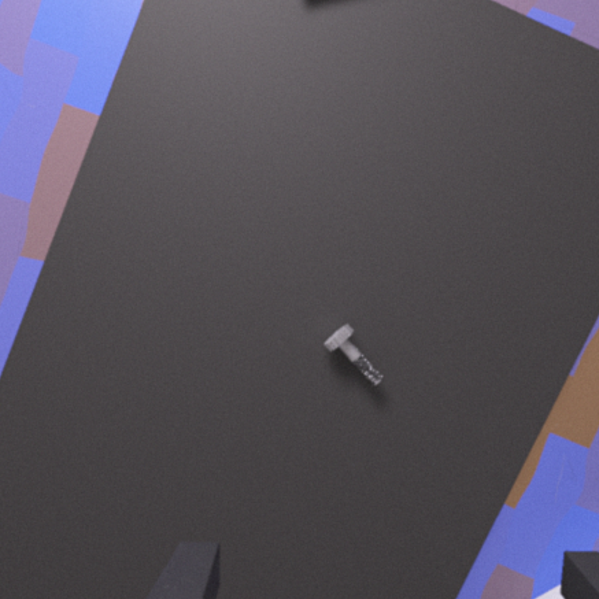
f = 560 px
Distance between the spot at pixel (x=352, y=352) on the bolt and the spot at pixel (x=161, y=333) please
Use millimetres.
approx. 149 mm
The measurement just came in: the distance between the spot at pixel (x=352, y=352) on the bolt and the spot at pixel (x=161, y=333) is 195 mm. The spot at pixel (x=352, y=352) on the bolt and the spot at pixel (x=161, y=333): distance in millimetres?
195 mm
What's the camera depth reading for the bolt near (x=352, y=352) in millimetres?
approx. 536 mm
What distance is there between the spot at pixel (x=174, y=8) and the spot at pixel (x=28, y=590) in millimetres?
approx. 614 mm
